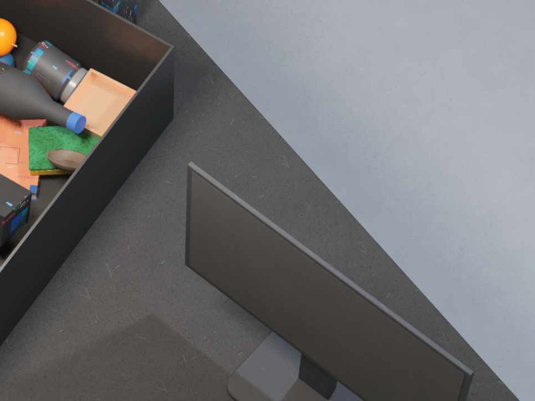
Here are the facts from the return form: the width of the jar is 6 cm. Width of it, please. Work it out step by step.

Physical span ≈ 6.0 cm (from the question)
Answer: 6.0 cm
